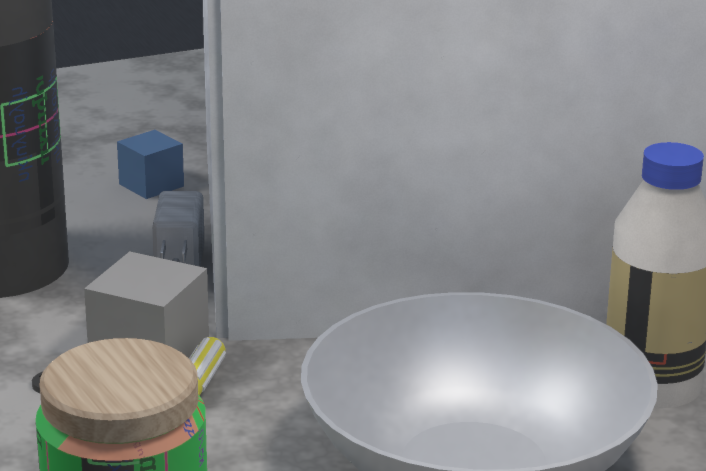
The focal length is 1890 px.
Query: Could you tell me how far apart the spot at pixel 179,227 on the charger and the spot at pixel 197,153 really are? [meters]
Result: 0.191 m
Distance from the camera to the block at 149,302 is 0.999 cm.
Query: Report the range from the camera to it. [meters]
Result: I think there's been a mix-up: it looks like 0.999 m, not 0.999 cm.
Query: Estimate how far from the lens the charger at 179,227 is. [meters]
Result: 1.111 m
